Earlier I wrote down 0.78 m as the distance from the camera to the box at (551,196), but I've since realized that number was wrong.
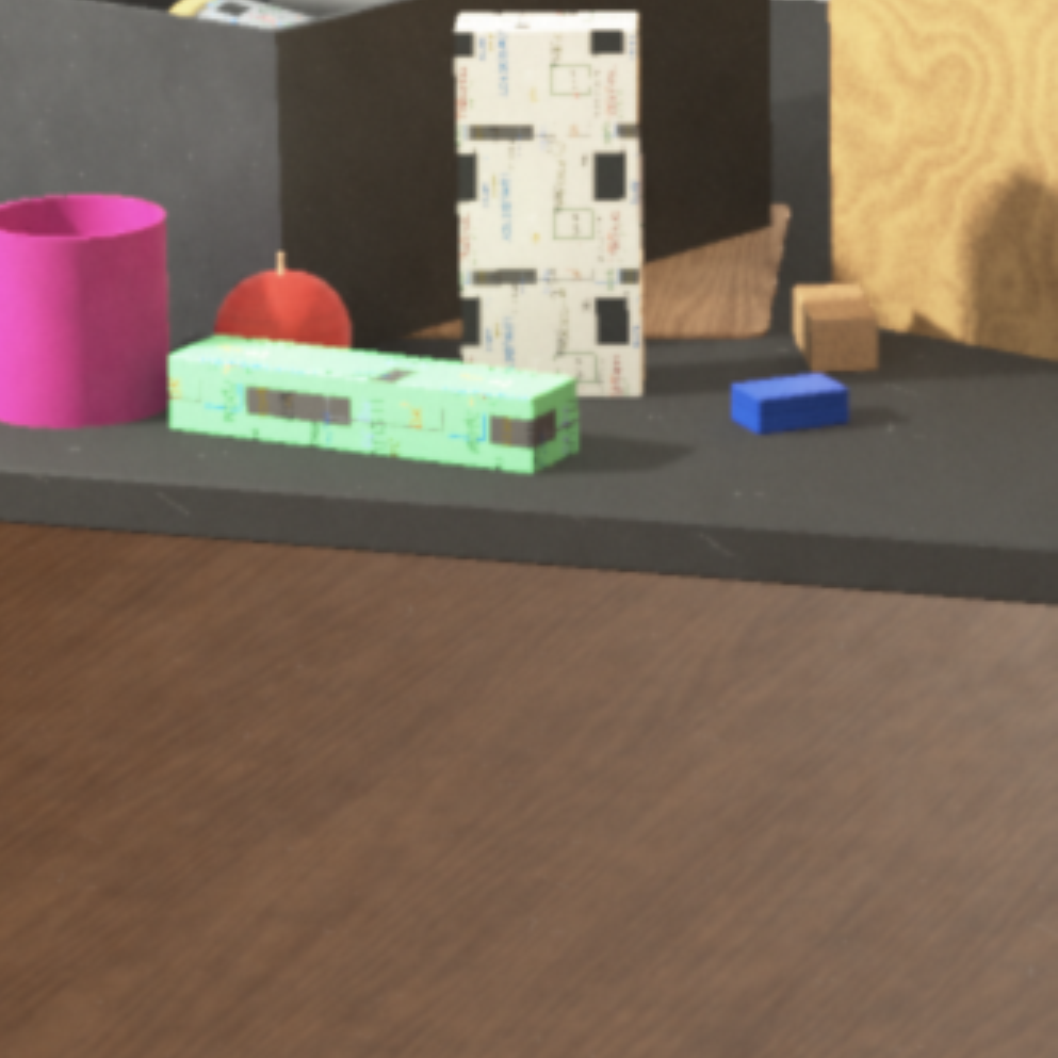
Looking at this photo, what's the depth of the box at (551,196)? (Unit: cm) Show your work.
True size ≈ 8.6 cm
Edge pixels: (461, 206), (640, 203)
Size in the image = √((640 − 461)² + (206 − 203)²) = 179 px
Focal length ≈ 7700 px
Distance = focal length × true size / size in the image = 7700 × 8.6 / 179 = 369.9 cm
